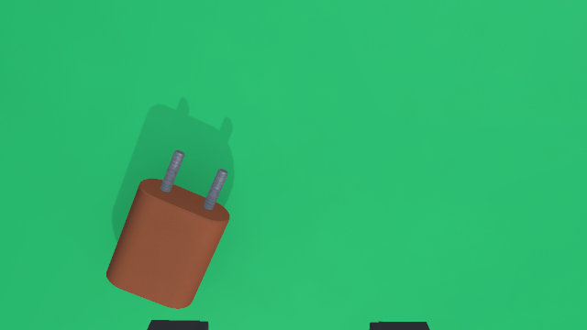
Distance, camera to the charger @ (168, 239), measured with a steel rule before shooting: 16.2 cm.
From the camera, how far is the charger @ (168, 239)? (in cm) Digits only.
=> 16.2
